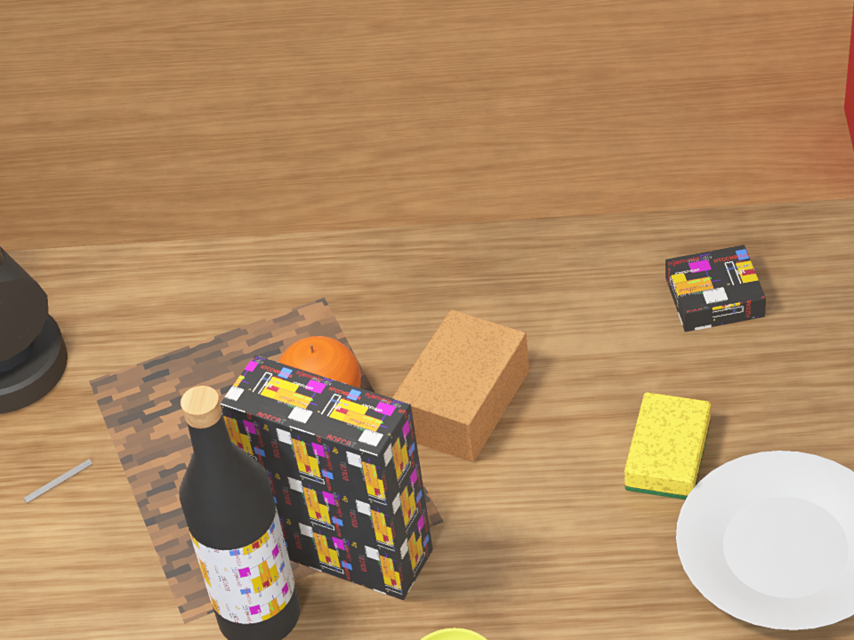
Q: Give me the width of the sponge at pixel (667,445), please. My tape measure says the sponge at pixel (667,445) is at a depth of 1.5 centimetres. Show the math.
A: 1.5 centimetres can't be right, so I'll go by the picture.
Depth ~ 180.1 cm
Opposite edges: (633, 438), (702, 453)
Span in pixels = sqrt((702 - 633)**2 + (453 - 438)**2) = 71 px
Focal length ~ 1900 px
Actual span = depth * span in pixels / focal length = 180.1 * 71 / 1900 = 6.7 cm
